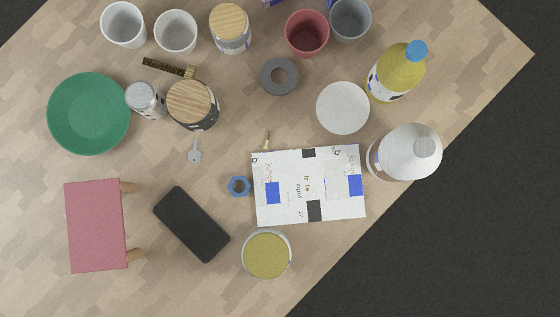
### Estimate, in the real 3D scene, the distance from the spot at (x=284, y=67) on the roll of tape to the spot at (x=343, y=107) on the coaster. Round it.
5 in

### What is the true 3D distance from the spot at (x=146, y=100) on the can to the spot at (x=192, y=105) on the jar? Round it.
3 in

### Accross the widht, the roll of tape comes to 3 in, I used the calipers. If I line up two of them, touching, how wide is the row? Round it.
6 in

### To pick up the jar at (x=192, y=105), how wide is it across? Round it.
3 in

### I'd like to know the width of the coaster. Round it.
4 in

